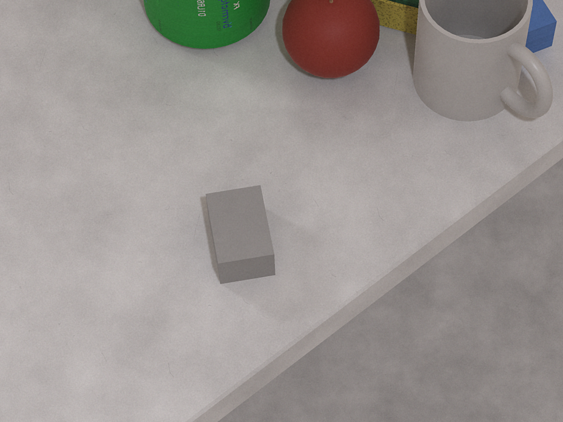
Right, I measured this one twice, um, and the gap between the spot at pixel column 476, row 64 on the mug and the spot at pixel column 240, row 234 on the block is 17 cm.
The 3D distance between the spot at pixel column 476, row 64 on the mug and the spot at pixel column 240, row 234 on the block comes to 17 cm.
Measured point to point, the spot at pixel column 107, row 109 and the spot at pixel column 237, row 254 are 14.6 cm apart.
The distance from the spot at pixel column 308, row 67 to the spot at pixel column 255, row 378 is 19.8 cm.
